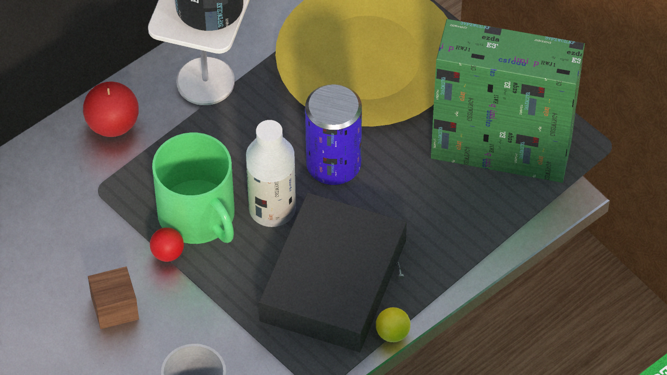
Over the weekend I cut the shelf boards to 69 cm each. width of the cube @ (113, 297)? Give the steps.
Distance from the camera ~ 278.3 cm
Endpoints: (93, 302), (134, 292)
Size in the image = sqrt((134 - 93)**2 + (302 - 292)**2) = 42 px
Focal length ~ 2450 px
Actual size = distance from the camera * size in the image / focal length = 278.3 * 42 / 2450 = 4.8 cm
